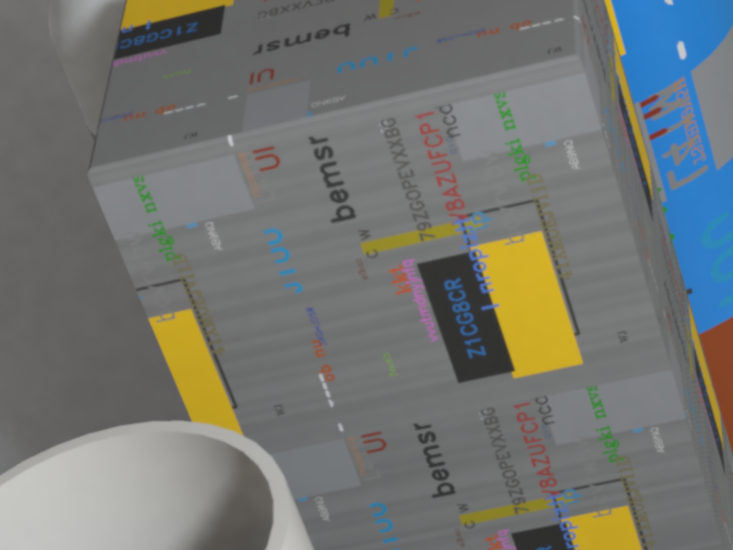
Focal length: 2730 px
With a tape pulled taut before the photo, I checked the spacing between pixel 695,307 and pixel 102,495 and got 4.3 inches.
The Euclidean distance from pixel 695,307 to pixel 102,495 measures 4.3 inches.
